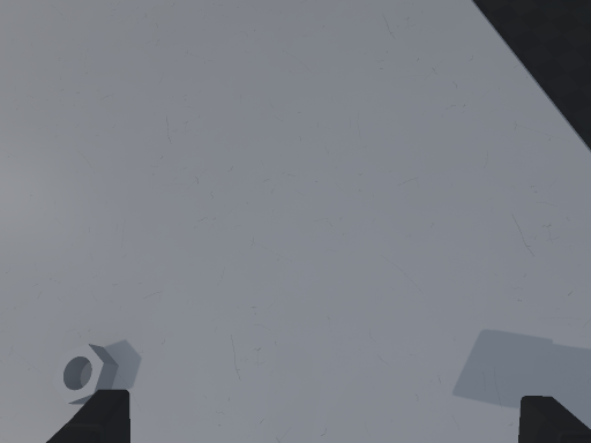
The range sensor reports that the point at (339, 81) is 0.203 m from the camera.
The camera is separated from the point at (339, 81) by 0.203 m.
